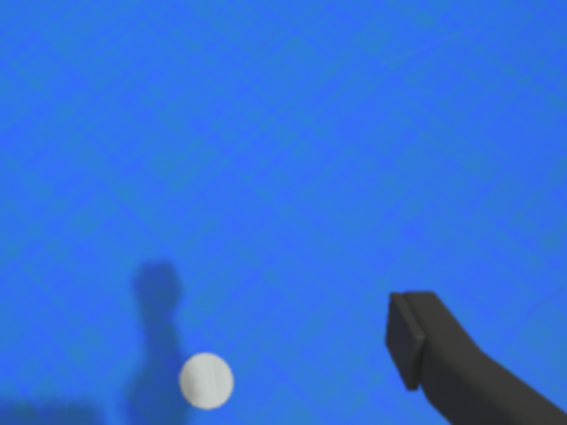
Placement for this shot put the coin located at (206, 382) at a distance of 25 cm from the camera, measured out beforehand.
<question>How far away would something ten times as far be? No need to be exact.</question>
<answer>250 cm.</answer>
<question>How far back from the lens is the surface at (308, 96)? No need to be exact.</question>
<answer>29 cm.</answer>
